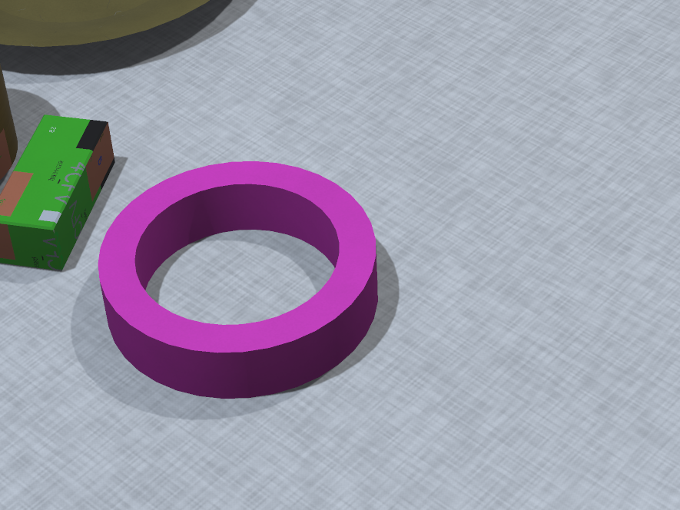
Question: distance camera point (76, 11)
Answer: about 80.4 cm

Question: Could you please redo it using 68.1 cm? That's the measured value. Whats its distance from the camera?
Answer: 68.1 cm

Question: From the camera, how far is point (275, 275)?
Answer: about 57.4 cm

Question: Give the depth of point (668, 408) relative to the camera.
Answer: about 52.5 cm

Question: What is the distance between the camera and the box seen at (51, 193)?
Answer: about 57.9 cm

